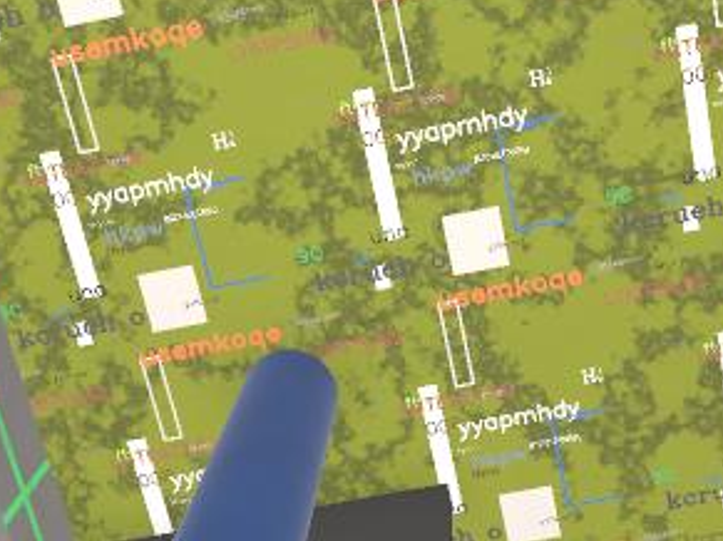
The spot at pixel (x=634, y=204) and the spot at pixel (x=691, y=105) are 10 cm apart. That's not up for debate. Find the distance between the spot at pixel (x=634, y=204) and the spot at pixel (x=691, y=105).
10 cm.

